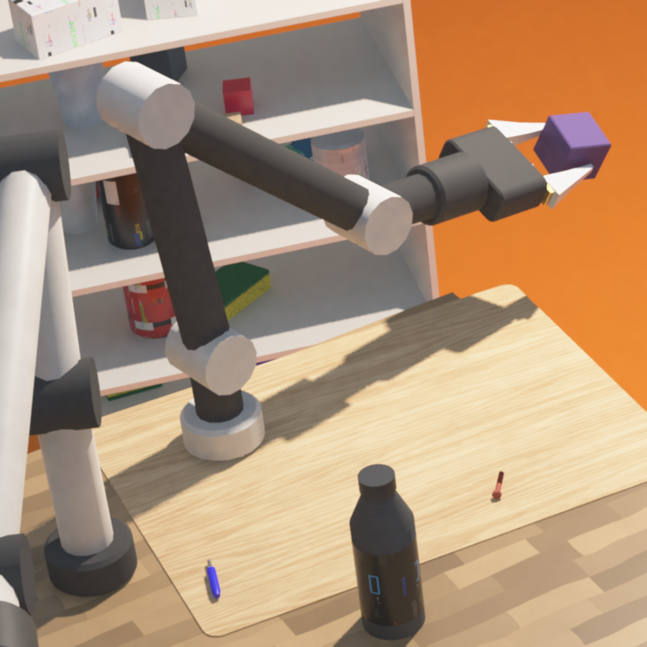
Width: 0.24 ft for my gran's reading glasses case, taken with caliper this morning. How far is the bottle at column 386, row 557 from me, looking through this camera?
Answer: The bottle at column 386, row 557 sits 6.1 ft from the camera.
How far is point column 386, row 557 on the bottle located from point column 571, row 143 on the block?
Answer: Between point column 386, row 557 on the bottle and point column 571, row 143 on the block, the distance is 2 ft.
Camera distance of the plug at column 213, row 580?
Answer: The plug at column 213, row 580 is at a depth of 6.5 ft.
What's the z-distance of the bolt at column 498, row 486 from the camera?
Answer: Along the camera's viewing axis, the bolt at column 498, row 486 is 6.7 ft out.
